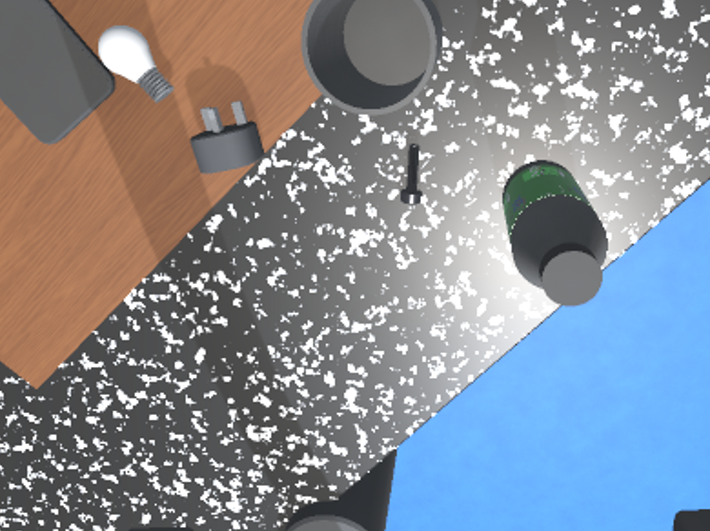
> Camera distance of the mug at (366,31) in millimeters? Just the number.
444
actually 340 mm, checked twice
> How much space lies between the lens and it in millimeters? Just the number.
340
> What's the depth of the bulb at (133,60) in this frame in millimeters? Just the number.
346
